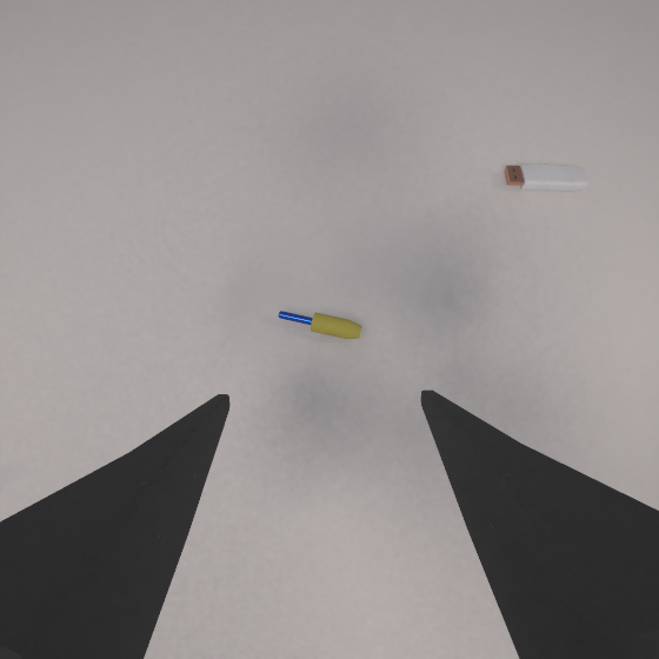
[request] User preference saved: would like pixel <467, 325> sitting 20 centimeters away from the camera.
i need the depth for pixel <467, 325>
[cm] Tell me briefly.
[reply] Maybe 23.7 cm.
